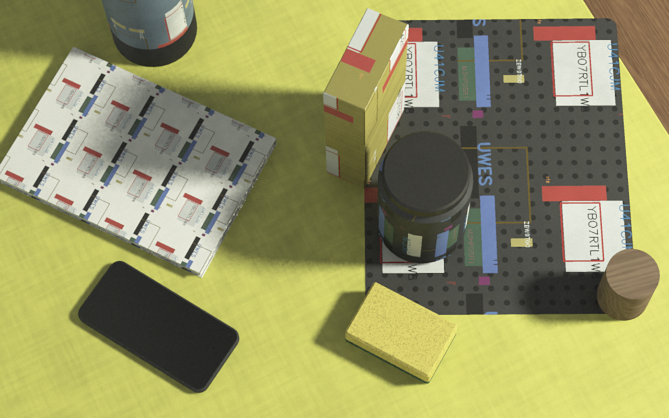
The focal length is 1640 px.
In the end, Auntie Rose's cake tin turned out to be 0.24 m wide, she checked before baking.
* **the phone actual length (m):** 0.15
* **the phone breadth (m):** 0.07
